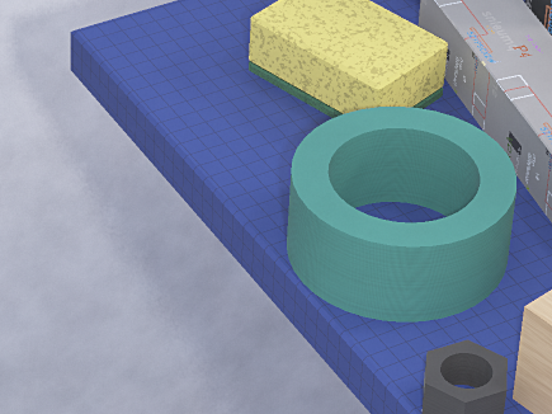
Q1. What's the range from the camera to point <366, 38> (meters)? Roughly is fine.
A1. The depth of point <366, 38> is 1.5 m.

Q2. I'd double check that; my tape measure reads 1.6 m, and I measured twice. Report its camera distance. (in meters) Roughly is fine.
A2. The distance between the lens and point <366, 38> is 1.6 m.

